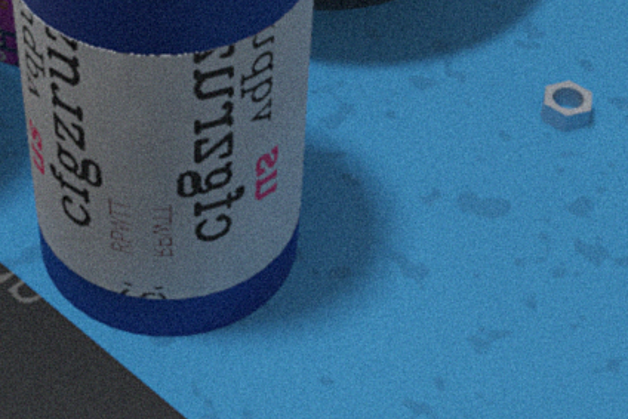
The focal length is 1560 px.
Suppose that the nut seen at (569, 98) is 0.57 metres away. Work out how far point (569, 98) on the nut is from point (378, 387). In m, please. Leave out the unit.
0.15
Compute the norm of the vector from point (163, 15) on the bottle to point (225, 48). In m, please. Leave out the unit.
0.02
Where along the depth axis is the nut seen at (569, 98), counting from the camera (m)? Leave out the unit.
0.57
